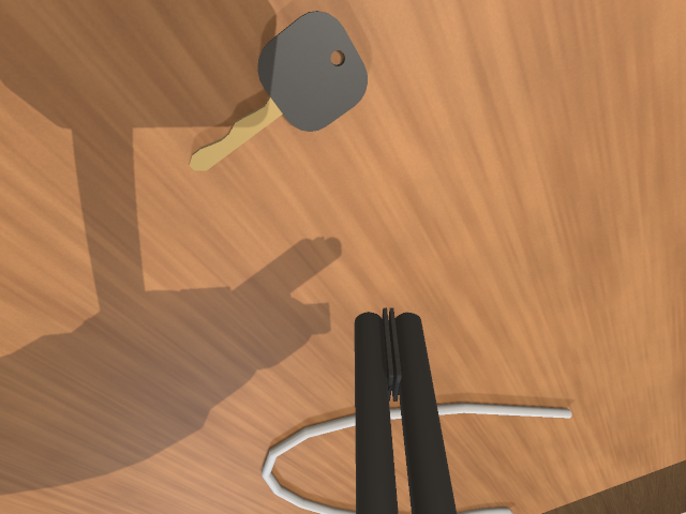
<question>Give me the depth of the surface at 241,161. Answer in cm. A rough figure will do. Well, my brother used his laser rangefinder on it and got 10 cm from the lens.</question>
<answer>10 cm</answer>
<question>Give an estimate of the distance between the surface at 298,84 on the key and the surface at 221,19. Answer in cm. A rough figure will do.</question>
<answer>~2 cm</answer>
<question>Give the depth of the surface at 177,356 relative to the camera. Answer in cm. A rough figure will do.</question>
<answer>~14 cm</answer>
